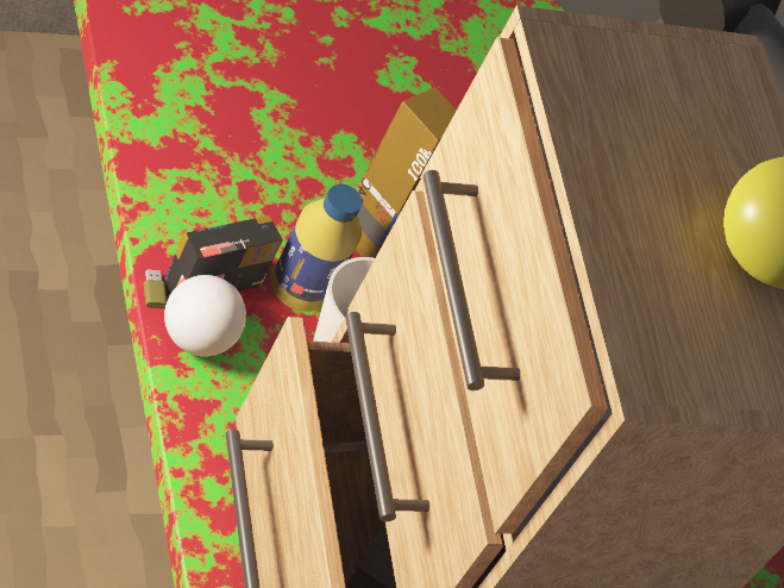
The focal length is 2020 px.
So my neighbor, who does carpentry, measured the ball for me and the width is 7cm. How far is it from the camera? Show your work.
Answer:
Physical span = 7.0 cm, as given
Edges: (164, 315), (245, 315)
Apparent span = 245 - 164 = 81 px
Distance = focal length · physical span / apparent span = 2020 · 7.0 / 81 = 174.6 cm
